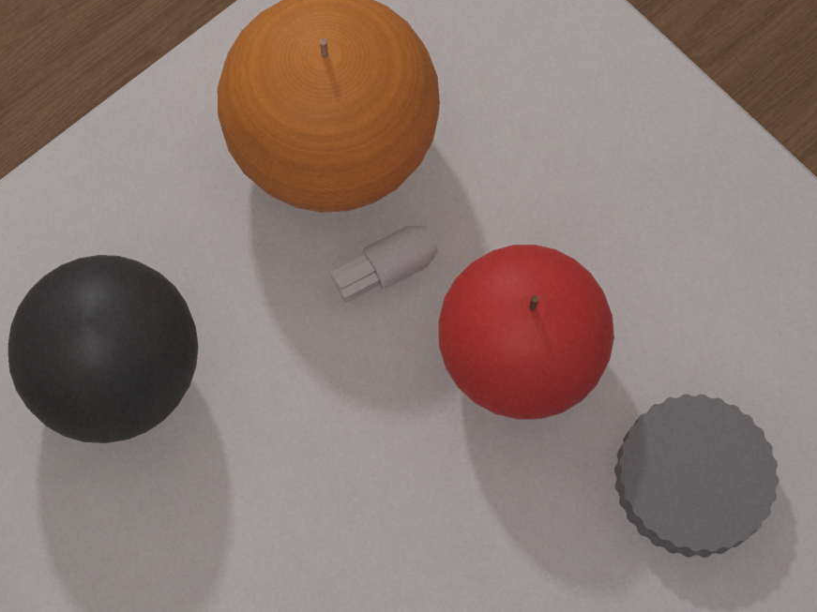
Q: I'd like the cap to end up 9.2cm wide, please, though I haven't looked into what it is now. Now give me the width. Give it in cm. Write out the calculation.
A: Distance ≈ 54.4 cm
Edges: (632, 426), (761, 526)
Span in the image = √((761 − 632)² + (526 − 426)²) = 163 px
Focal length ≈ 1530 px
Real span = distance × span in the image ÷ focal length = 54.4 × 163 ÷ 1530 = 5.8 cm
